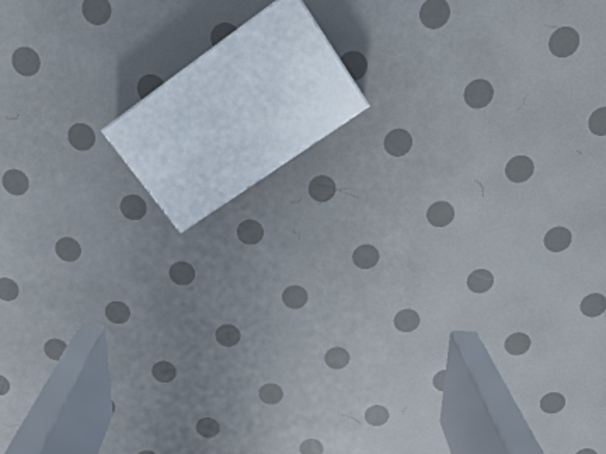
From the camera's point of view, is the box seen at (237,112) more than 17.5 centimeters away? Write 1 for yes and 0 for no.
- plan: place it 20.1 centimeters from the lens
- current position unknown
1
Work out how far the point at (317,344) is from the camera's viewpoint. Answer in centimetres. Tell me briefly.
Maybe 28.2 centimeters.
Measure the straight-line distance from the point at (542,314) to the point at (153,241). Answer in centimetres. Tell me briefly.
About 15.7 centimeters.
